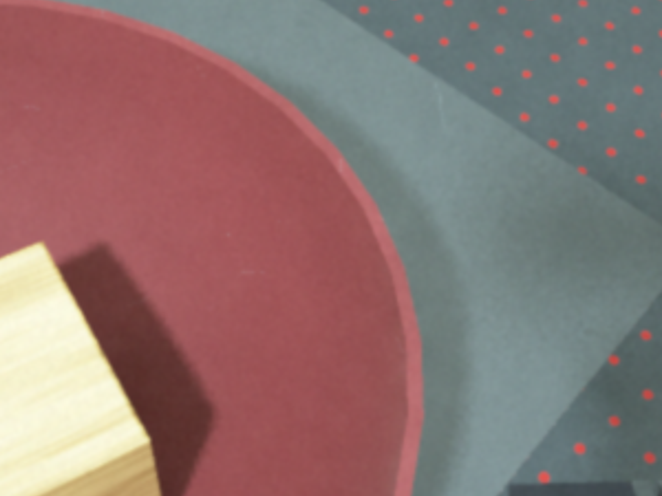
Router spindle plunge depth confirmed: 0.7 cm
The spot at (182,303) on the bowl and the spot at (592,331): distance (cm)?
Looks like 11.8 cm.

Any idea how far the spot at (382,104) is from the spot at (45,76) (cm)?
approx 11.9 cm

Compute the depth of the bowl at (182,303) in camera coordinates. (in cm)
The bowl at (182,303) sits about 30.4 cm away.

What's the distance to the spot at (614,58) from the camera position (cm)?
38.9 cm, roughly.

